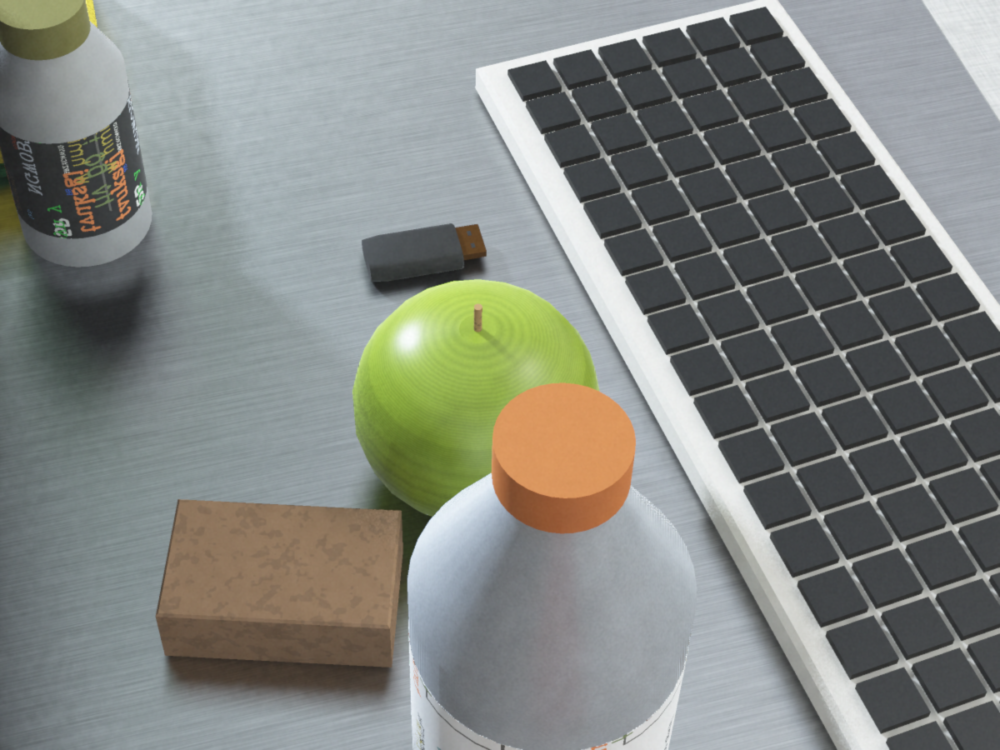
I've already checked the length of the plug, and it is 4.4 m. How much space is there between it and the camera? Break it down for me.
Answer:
4.4 m can't be right, so I'll go by the picture.
True size ≈ 4.4 cm
Edge pixels: (365, 261), (482, 241)
Size in the image = √((482 − 365)² + (261 − 241)²) = 119 px
Focal length ≈ 1820 px
Distance from the camera = focal length × true size ÷ size in the image = 1820 × 4.4 ÷ 119 = 67.3 cm
